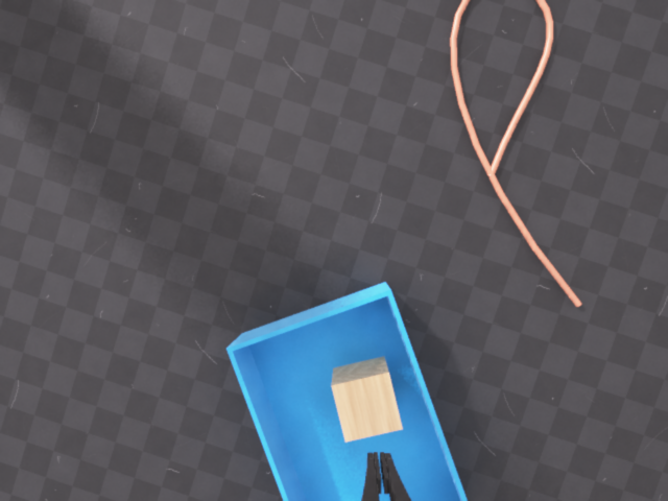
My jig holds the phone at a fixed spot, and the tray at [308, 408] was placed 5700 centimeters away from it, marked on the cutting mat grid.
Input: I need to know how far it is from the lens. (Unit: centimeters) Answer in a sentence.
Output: That 5700 centimeters doesn't fit this picture. I'd estimate 23.7 centimeters.
